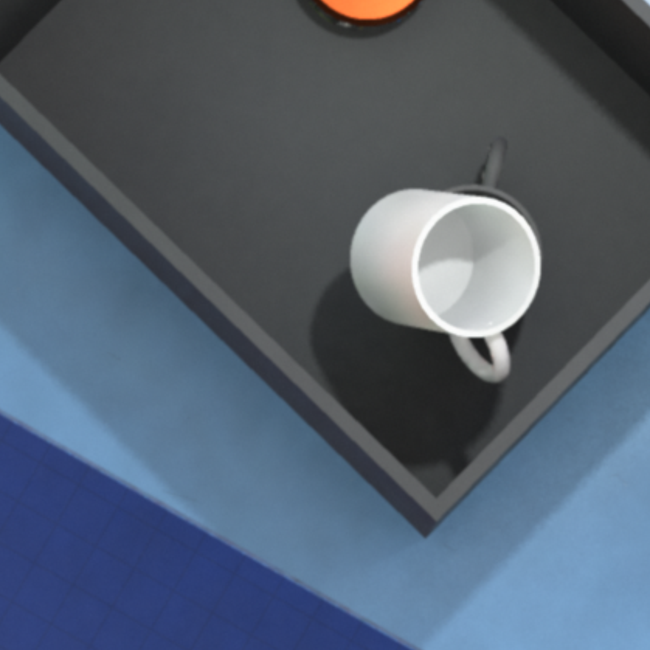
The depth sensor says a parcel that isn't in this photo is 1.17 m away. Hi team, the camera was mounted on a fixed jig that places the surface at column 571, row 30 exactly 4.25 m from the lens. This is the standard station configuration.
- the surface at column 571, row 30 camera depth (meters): 4.25
